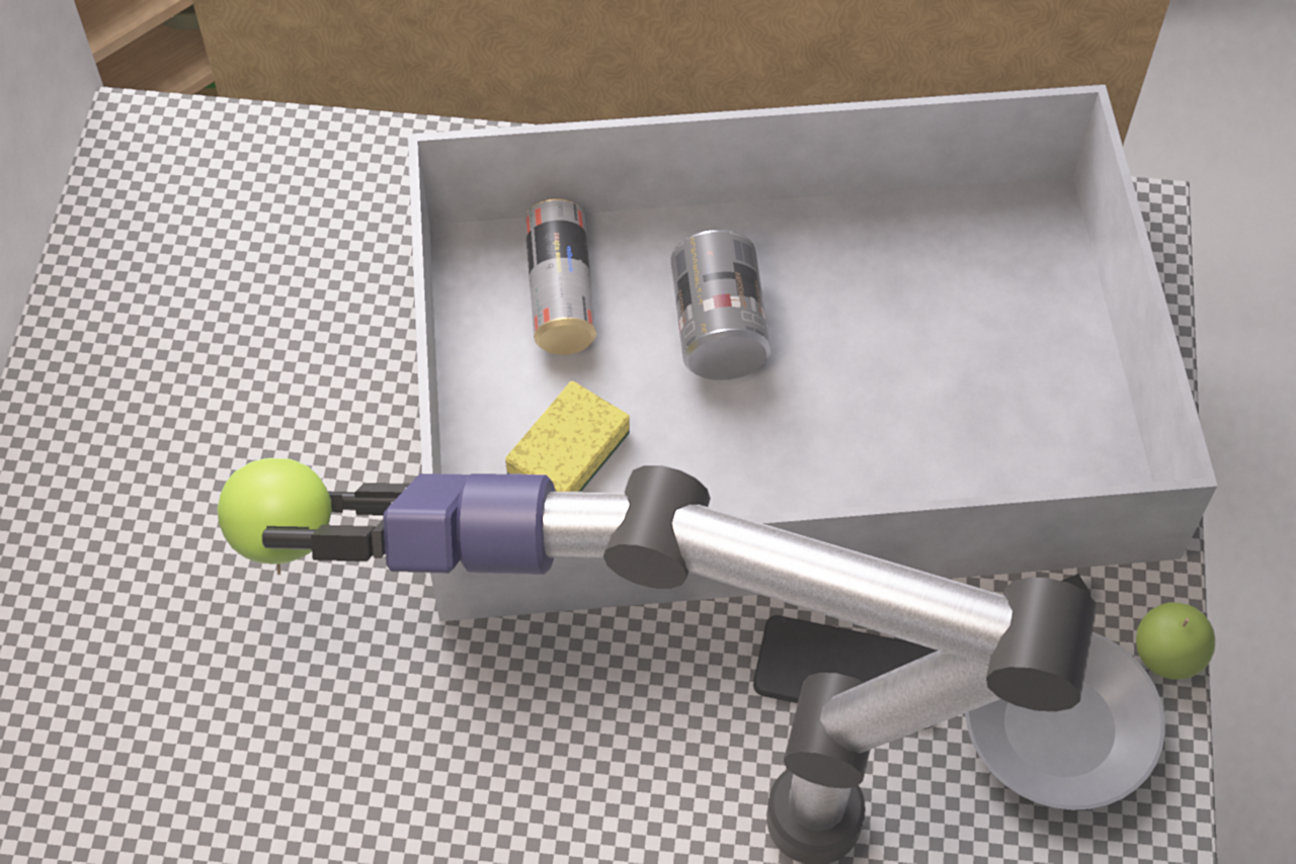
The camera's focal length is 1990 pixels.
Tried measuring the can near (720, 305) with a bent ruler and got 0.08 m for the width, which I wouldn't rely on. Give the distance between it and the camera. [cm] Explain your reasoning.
Actual span: about 7.3 cm
Edge pixels: (677, 310), (763, 298)
Apparent span = sqrt((763 - 677)^2 + (310 - 298)^2) = 87 px
Depth = focal length * actual span / apparent span = 1990 * 7.3 / 87 = 167.0 cm
